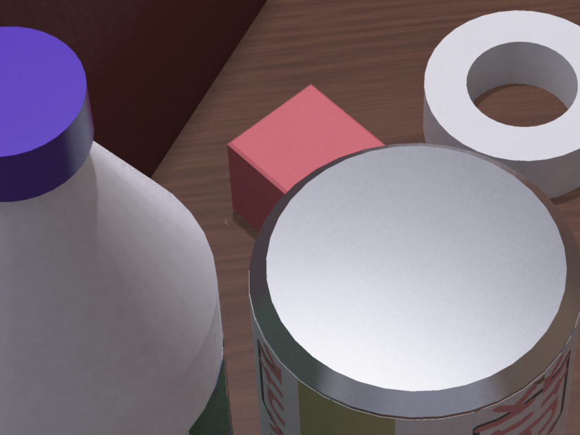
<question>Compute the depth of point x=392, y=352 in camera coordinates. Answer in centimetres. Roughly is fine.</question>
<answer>47</answer>
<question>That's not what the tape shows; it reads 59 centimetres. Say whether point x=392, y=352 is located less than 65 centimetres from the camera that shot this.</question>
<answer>yes</answer>
